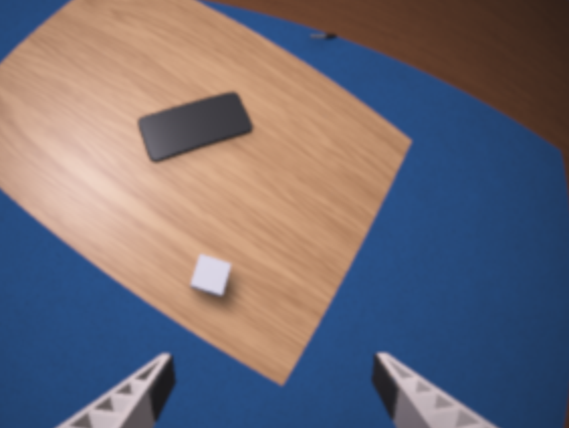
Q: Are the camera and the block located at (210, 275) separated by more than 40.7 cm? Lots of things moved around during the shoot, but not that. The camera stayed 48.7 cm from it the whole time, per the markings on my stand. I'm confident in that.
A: yes
